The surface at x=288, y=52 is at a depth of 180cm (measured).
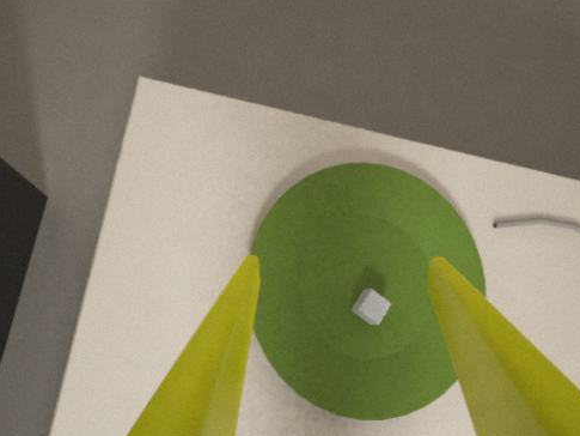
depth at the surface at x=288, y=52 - 180cm
